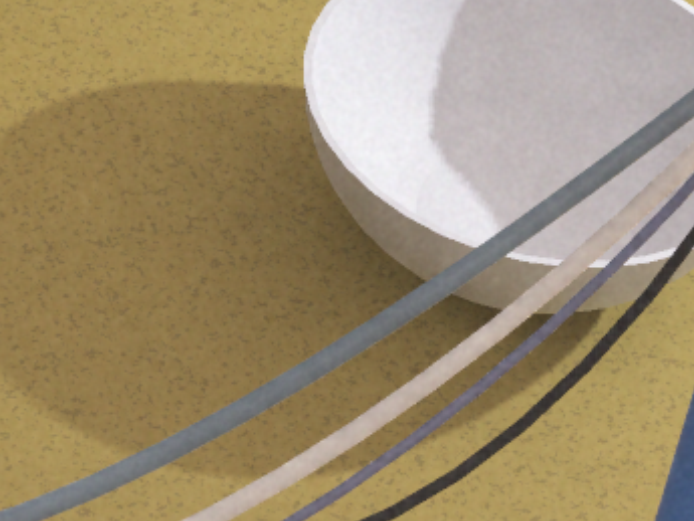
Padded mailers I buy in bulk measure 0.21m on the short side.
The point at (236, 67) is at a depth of 2.04m.
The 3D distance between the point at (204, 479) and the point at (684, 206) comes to 0.21m.
